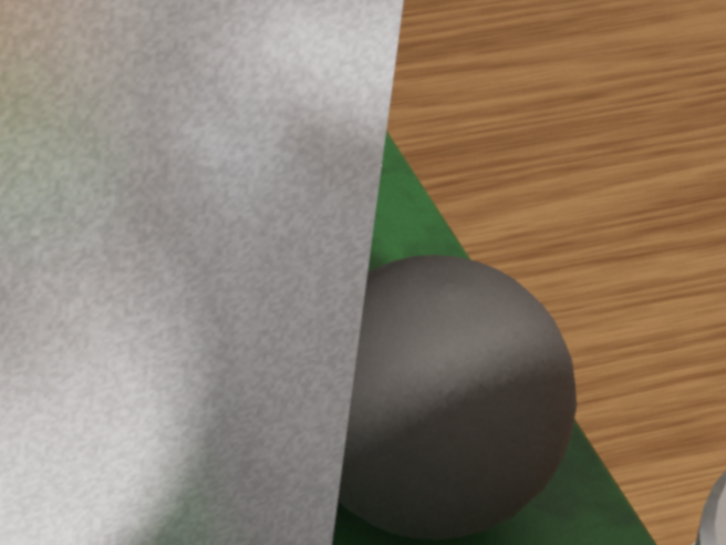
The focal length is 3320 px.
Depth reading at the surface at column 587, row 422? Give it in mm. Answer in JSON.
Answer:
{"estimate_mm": 1763}
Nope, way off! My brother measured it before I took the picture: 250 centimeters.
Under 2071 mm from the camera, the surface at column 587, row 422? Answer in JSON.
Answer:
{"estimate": false}
